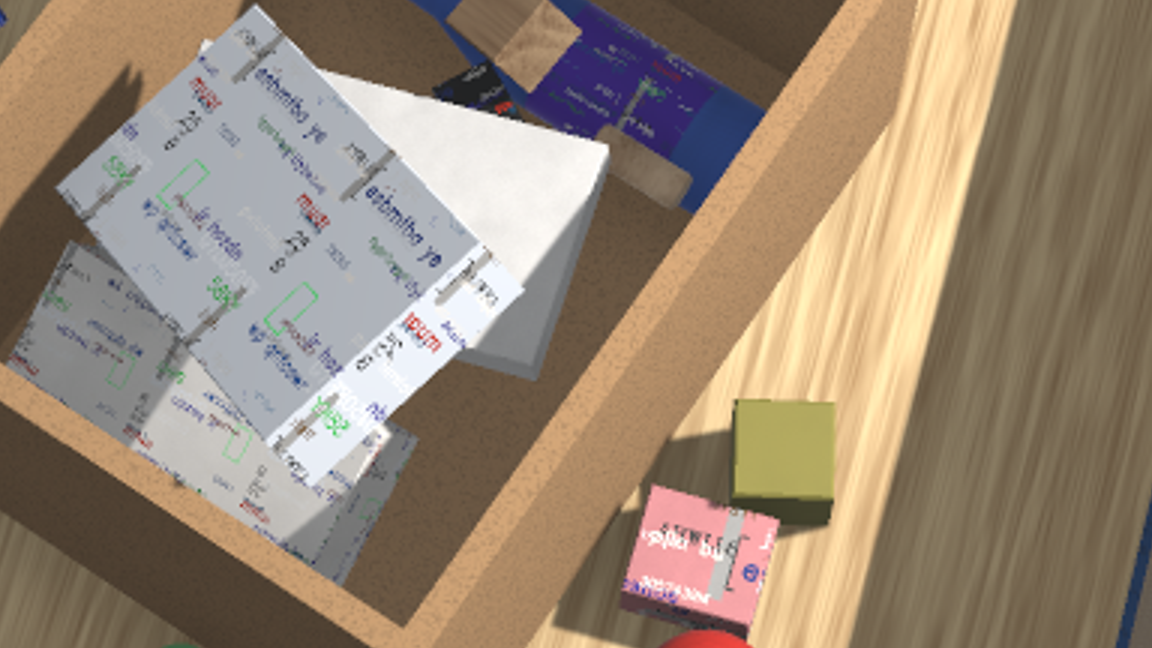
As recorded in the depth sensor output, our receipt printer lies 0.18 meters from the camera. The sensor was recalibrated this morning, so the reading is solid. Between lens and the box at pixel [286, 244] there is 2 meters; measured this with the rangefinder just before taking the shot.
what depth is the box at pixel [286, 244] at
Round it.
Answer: 2 meters.
